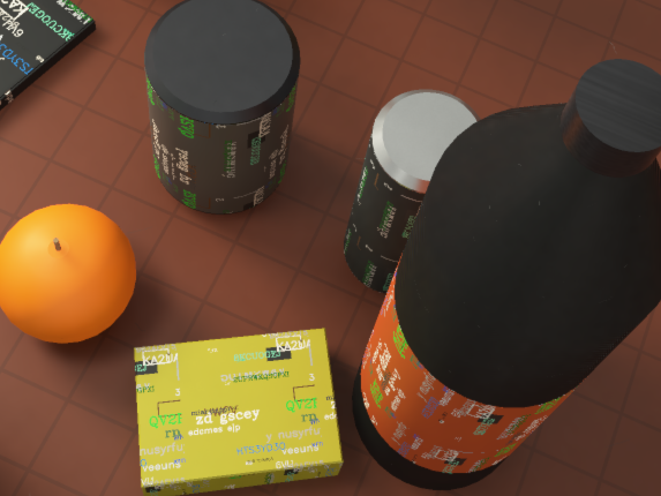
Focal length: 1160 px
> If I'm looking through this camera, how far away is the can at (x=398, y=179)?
around 50.6 cm
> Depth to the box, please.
around 54.9 cm
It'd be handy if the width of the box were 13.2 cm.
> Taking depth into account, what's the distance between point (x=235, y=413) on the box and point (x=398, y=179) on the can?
around 14.3 cm
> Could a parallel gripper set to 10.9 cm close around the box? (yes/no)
yes
